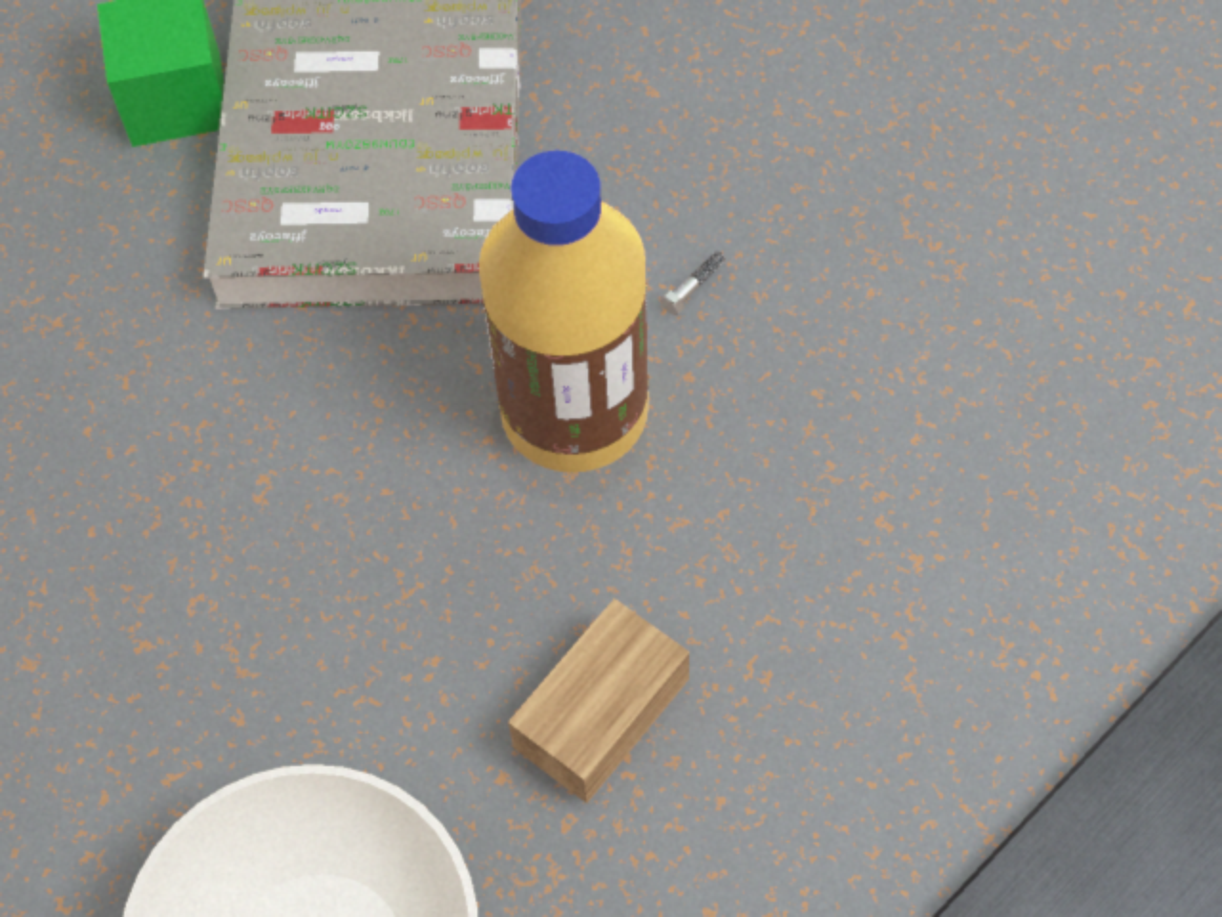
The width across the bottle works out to 5.7 centimeters.
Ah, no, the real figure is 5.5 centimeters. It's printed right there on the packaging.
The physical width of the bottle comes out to 5.5 centimeters.
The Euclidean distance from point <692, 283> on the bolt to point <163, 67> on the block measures 23 centimeters.
